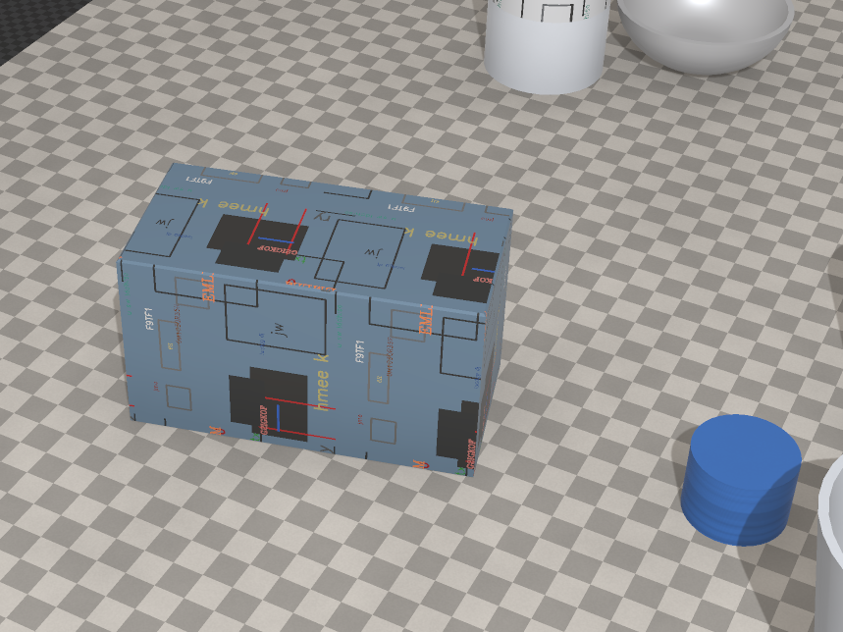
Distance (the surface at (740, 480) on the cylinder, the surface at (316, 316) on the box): 154mm
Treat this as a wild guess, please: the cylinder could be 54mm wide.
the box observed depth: 572mm
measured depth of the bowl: 867mm
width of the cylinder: 37mm
